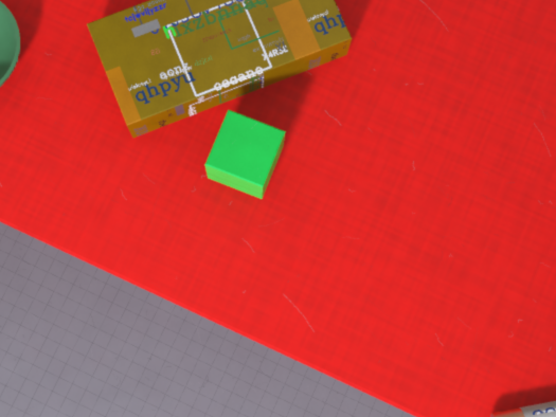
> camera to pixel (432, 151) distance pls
27.3 in
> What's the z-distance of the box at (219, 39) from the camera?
26.2 in
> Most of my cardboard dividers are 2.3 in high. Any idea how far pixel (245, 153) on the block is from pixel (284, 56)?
3.4 in
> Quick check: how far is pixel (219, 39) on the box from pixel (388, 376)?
11.5 in
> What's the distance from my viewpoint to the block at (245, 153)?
25.2 in
